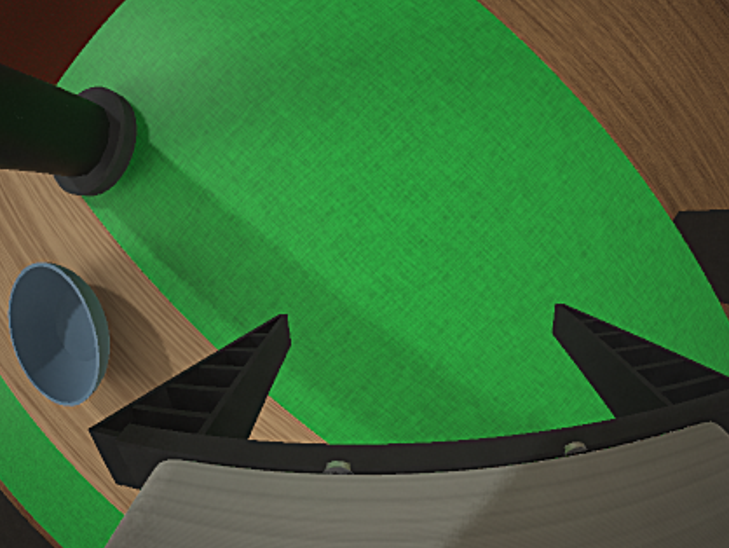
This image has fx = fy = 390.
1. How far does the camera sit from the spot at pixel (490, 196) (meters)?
0.263
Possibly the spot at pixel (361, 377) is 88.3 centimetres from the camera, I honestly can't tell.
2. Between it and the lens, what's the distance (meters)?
0.28
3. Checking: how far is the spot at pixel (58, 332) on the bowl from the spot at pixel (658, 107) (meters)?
1.813
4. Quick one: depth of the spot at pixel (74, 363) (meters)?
0.277
